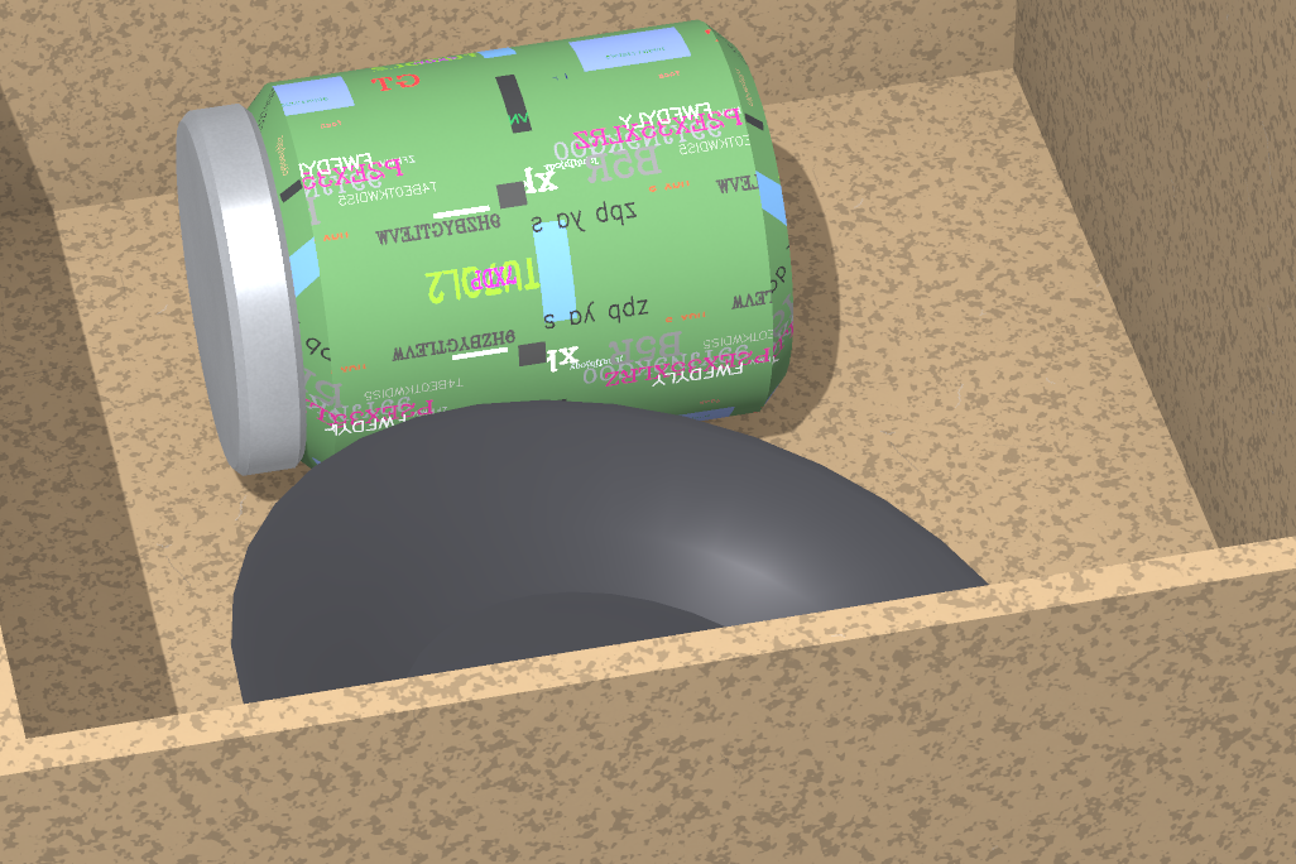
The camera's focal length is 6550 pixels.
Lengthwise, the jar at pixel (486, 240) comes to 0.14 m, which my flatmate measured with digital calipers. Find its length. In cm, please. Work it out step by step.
Actual size = 14.0 cm (from the question)
No estimate is needed, so the answer is 14.0 cm.
